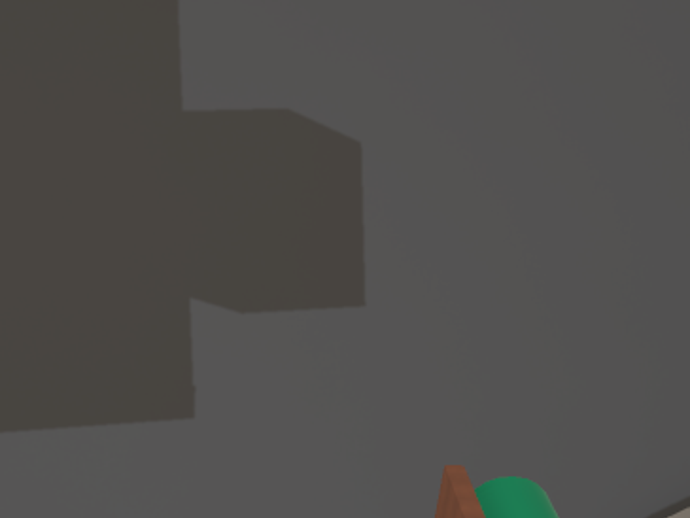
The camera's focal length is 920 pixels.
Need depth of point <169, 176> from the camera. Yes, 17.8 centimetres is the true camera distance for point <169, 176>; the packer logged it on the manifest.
17.8 centimetres.
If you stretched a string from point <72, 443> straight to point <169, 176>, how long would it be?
Around 5.6 centimetres.
